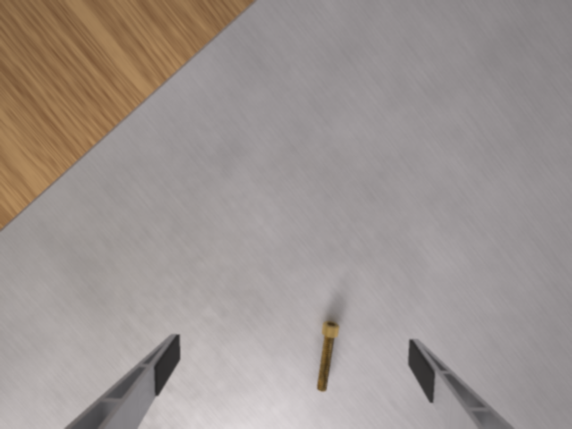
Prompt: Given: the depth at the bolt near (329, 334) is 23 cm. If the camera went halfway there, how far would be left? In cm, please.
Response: 11.5 cm

